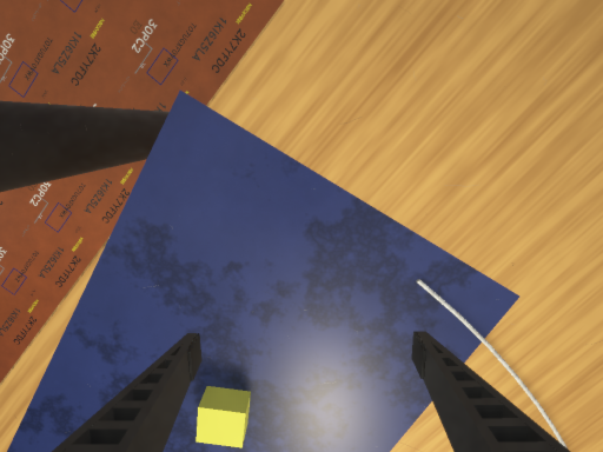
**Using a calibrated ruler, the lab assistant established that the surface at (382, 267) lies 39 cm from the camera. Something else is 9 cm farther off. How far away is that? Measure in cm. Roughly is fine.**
That would be 48 cm.

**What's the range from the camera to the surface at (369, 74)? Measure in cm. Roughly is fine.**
The camera is 34 cm from the surface at (369, 74).

